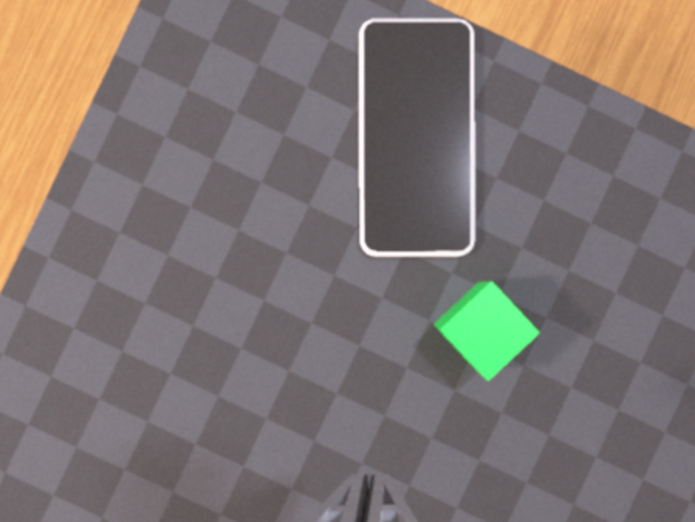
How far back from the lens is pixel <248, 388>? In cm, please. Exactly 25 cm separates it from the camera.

25 cm

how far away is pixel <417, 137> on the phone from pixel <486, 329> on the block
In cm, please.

About 10.7 cm

